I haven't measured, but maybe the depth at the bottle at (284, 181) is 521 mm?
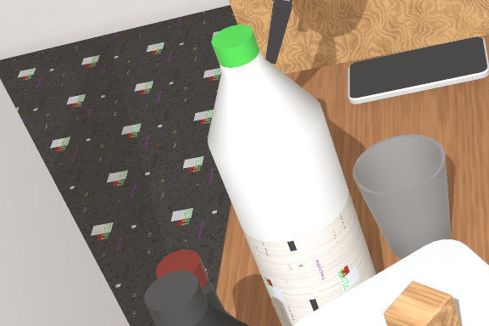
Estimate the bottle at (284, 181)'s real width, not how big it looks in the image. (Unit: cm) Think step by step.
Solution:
Distance ≈ 88.0 cm
Edge pixels: (228, 194), (335, 150)
Span in pixels = √((335 - 228)² + (194 - 150)²) = 116 px
Focal length ≈ 1180 px
Physical span = distance × span in pixels / focal length = 88.0 × 116 / 1180 = 8.7 cm
